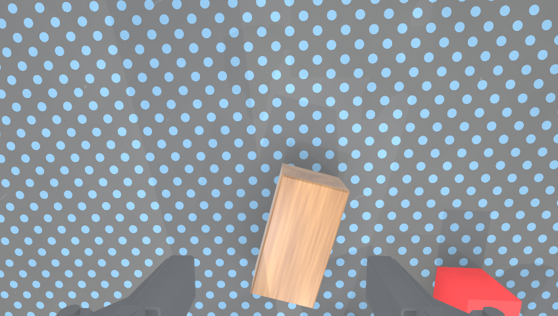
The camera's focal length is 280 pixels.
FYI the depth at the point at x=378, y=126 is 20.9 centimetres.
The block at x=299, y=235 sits 18.3 centimetres from the camera.
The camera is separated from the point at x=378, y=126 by 20.9 centimetres.
